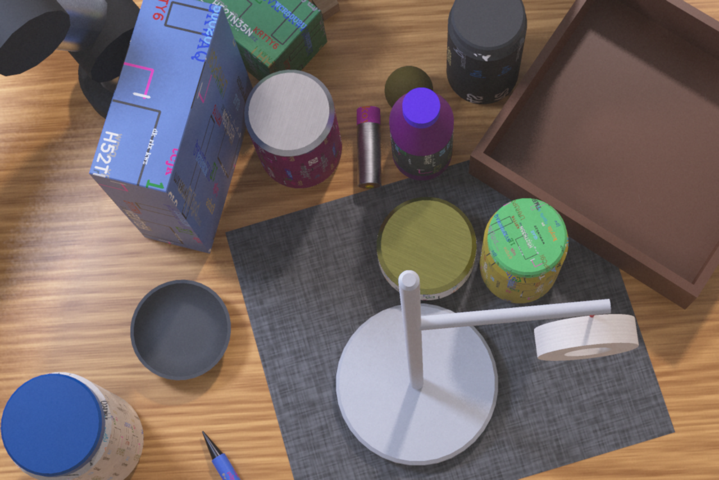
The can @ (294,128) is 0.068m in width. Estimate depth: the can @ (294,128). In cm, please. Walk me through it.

Physical size = 6.8 cm (your figure)
Edge pixels: (252, 143), (336, 115)
Size in the image = sqrt((336 - 252)^2 + (143 - 115)^2) = 89 px
Focal length ≈ 1420 px
Depth = focal length * physical size / size in the image = 1420 * 6.8 / 89 = 108.5 cm
